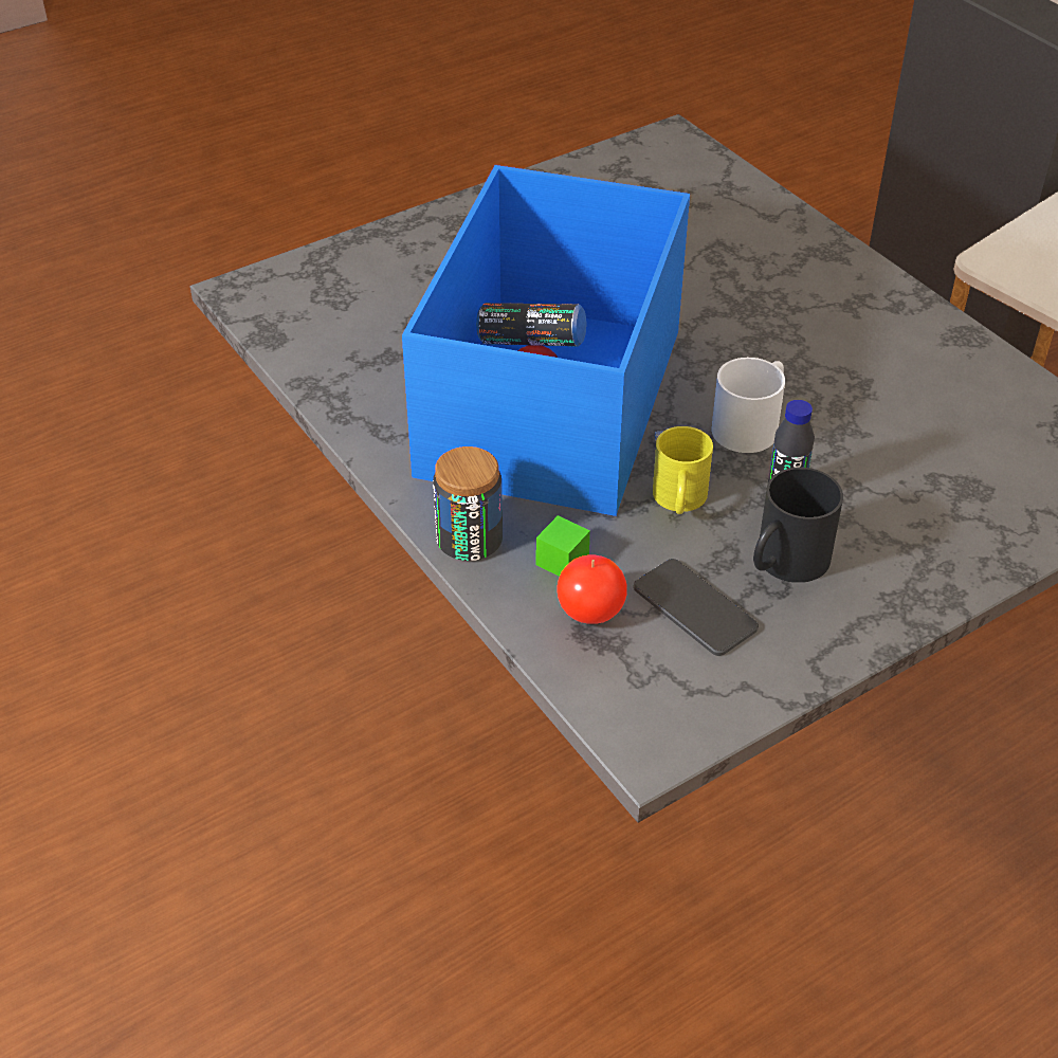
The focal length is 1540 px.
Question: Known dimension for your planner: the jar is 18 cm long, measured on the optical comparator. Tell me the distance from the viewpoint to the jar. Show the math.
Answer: Real size ≈ 18.0 cm (as stated)
Opposite edges: (465, 446), (471, 559)
Apparent size = √((471 - 465)² + (559 - 446)²) = 113 px
Distance from the camera = focal length × real size / apparent size = 1540 × 18.0 / 113 = 245.3 cm
